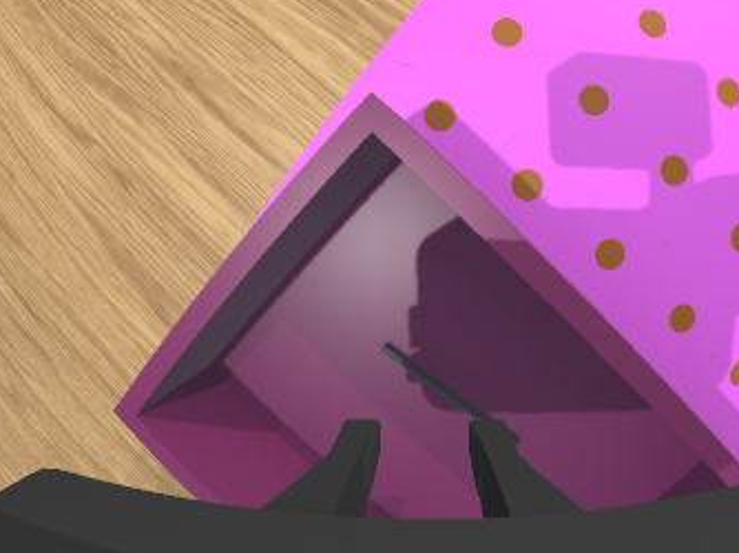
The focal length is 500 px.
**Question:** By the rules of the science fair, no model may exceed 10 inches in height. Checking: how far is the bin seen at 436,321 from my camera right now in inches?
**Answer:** 7

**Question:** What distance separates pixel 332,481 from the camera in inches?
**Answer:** 3.4

